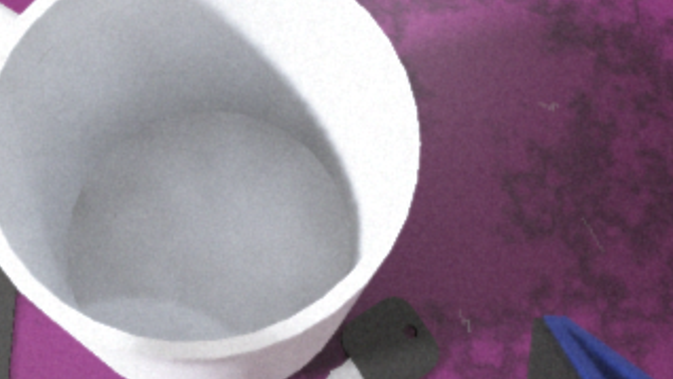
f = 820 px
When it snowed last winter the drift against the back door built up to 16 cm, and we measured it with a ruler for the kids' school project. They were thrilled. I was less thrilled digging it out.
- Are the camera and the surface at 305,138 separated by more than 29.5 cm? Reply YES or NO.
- NO
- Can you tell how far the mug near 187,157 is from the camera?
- about 24.2 cm
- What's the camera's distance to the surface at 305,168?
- about 24.5 cm
